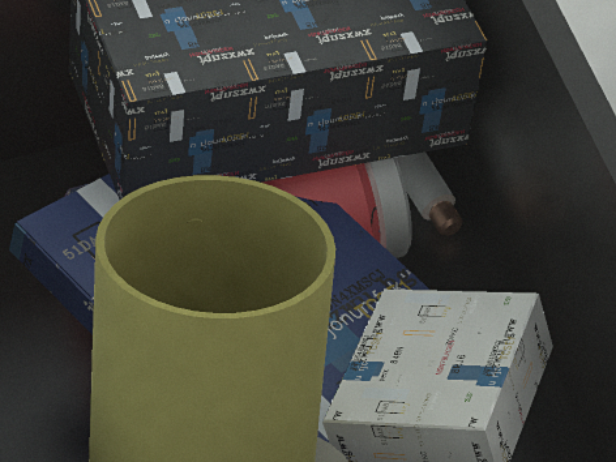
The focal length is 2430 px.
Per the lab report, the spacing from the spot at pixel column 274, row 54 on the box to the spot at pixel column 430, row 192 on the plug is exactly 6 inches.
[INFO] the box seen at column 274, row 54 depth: 43 inches
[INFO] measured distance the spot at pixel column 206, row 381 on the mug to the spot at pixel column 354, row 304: 8 inches
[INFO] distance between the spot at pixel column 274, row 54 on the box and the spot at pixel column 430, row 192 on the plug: 6 inches
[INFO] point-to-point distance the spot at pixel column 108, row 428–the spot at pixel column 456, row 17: 11 inches
